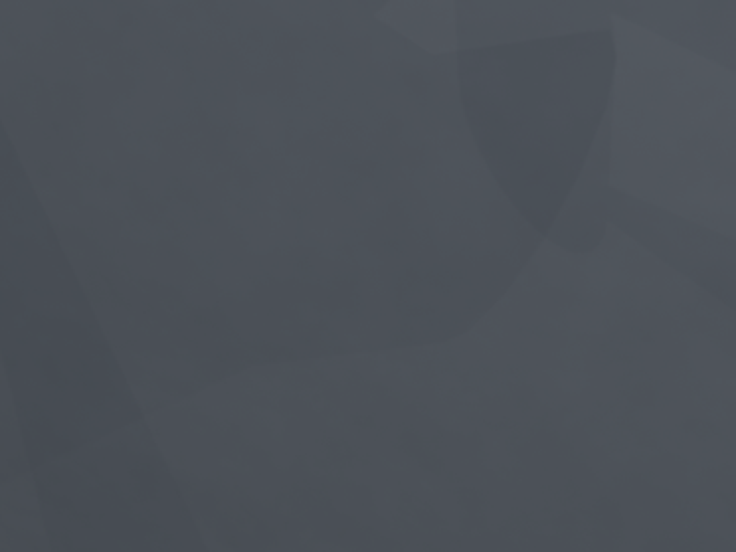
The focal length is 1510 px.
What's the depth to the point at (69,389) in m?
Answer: 1.025 m
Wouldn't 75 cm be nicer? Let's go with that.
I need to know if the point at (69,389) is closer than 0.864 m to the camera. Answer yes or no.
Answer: no
